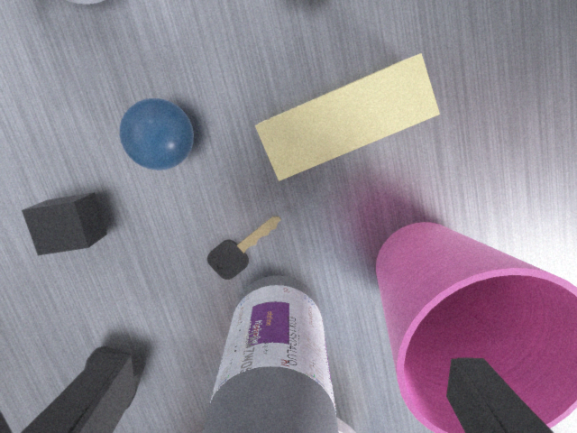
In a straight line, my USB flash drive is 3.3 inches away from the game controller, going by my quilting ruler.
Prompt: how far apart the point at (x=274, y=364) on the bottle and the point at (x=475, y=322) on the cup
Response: 5.2 inches

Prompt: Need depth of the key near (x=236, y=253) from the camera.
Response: 10.2 inches

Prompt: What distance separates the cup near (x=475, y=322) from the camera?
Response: 9.3 inches

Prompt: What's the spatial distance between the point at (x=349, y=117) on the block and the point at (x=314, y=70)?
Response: 1.8 inches

